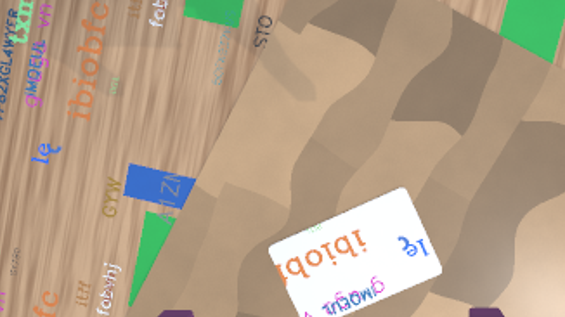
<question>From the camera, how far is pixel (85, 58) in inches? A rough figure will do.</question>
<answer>Approximately 10 inches.</answer>
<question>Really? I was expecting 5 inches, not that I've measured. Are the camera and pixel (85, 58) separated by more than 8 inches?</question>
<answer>Yep.</answer>
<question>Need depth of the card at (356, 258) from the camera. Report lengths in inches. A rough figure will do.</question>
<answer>Approximately 9 inches.</answer>
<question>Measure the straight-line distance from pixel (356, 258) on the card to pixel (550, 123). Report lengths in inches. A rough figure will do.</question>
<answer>Approximately 5 inches.</answer>
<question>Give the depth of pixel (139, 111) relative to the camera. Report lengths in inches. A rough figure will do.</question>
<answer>Approximately 10 inches.</answer>
